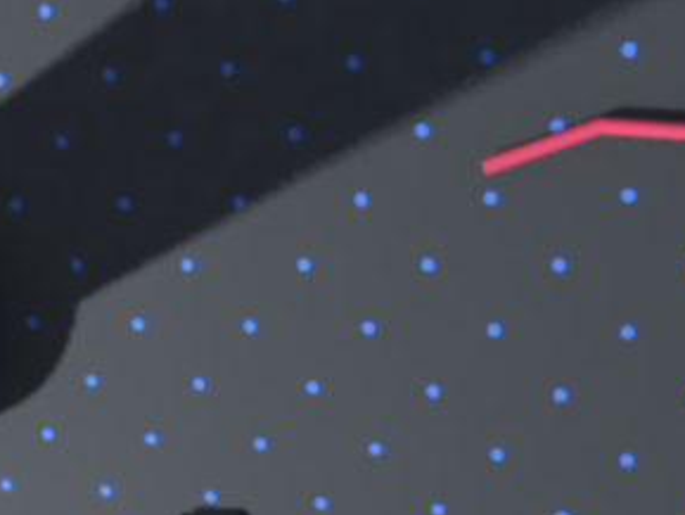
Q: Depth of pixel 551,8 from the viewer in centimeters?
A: Approx. 19.2 centimetres
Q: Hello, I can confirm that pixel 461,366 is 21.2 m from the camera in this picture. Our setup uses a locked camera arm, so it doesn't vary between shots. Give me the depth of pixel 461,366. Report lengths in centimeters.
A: About 21.2 centimetres, going by the photo. Is 21.2 m a typo?
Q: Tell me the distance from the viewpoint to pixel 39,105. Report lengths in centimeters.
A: Approx. 24.5 centimetres
